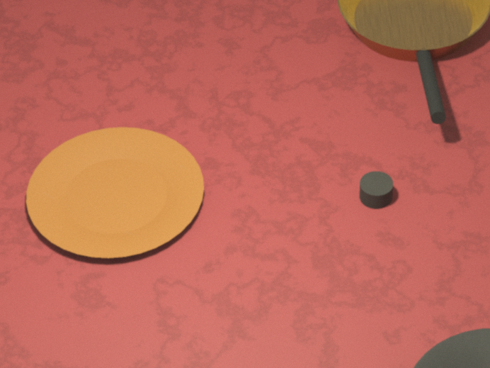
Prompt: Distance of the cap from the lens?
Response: 2.09 metres.

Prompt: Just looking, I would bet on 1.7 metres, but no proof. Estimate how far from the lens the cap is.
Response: 2.09 metres.

